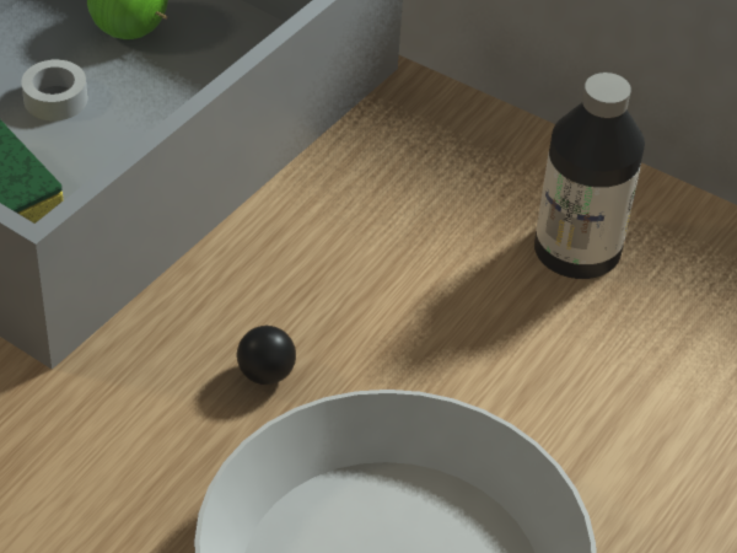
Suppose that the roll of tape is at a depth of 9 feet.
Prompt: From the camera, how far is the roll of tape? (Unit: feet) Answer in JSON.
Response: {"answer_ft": 9}

